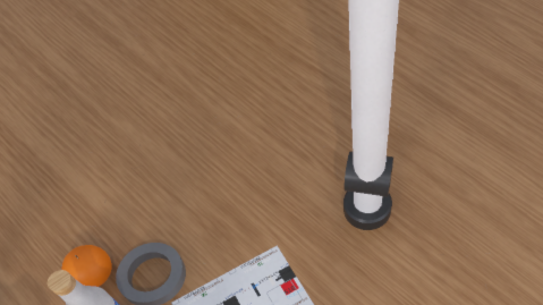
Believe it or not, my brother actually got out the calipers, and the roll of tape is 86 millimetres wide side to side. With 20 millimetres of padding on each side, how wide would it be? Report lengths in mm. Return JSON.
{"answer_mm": 126}
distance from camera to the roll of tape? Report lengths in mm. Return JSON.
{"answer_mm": 735}
